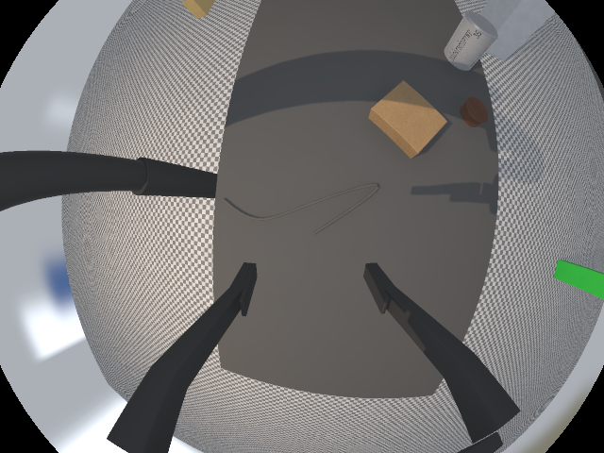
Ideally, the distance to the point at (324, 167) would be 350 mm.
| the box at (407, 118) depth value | 243 mm |
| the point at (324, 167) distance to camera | 308 mm |
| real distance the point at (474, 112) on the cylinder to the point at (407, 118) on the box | 143 mm |
